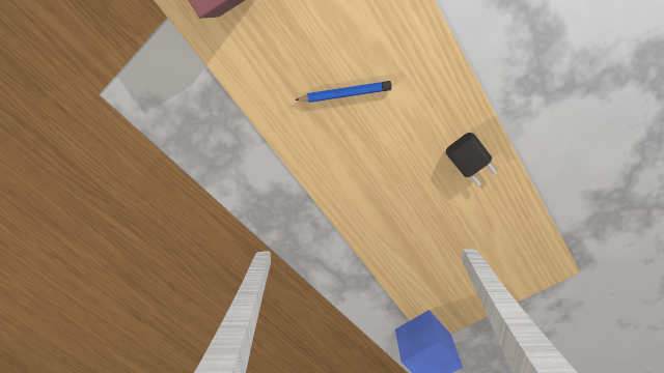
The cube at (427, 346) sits 0.444 m from the camera.
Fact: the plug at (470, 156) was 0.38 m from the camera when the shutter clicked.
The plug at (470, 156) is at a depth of 0.38 m.
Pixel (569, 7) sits 0.347 m from the camera.
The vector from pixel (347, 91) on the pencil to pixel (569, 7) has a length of 0.207 m.
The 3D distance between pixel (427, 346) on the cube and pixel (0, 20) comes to 1.552 m.
